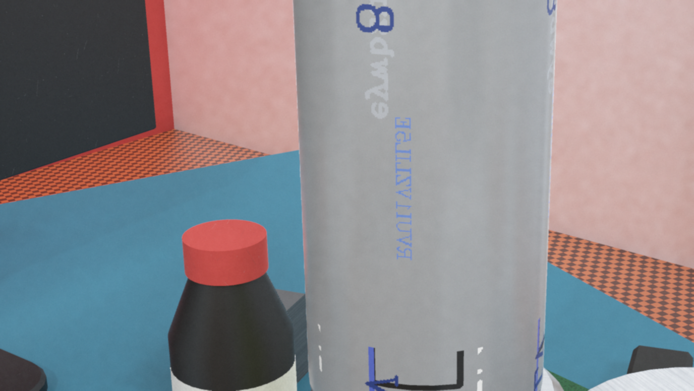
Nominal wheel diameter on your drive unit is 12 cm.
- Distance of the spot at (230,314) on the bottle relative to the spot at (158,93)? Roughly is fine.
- 390 cm
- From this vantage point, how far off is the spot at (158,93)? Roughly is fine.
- 421 cm
